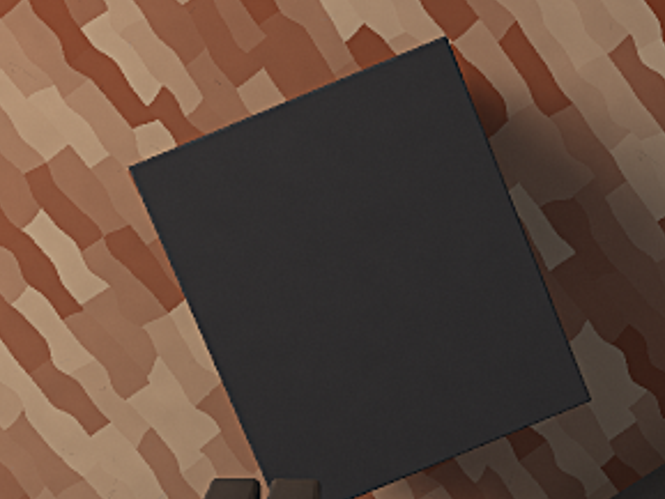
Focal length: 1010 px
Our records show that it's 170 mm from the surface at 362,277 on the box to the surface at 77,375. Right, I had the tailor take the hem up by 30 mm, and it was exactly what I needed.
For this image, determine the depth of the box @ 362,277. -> The depth is 321 mm.
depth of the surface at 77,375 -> The depth is 435 mm.
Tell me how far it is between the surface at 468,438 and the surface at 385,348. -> 40 mm
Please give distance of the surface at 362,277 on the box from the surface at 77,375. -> The answer is 170 mm.
